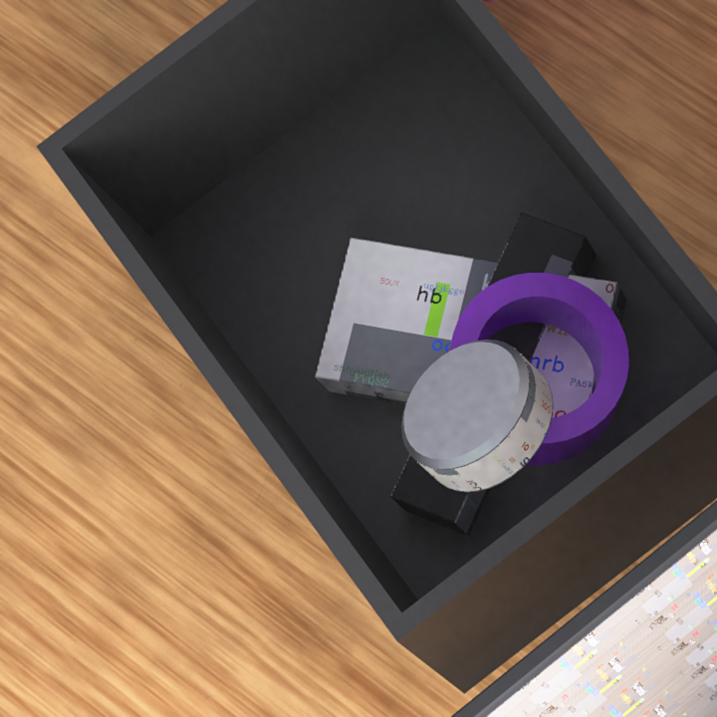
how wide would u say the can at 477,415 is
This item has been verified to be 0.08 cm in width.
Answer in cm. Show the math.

0.08 cm can't be right, so I'll go by the picture.
Depth ≈ 171.2 cm
Edges: (424, 468), (529, 363)
Size in pixels = √((529 − 424)² + (468 − 363)²) = 148 px
Focal length ≈ 3030 px
Real size = depth × size in pixels / focal length = 171.2 × 148 / 3030 = 8.4 cm
